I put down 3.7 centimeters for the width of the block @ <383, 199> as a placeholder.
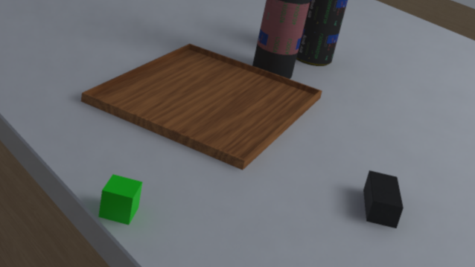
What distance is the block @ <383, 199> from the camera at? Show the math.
Actual span ≈ 3.8 cm
Edge pixels: (364, 194), (402, 204)
Span in the image = √((402 − 364)² + (204 − 194)²) = 39 px
Focal length ≈ 650 px
Depth = focal length × actual span ÷ span in the image = 650 × 3.8 ÷ 39 = 63.3 cm
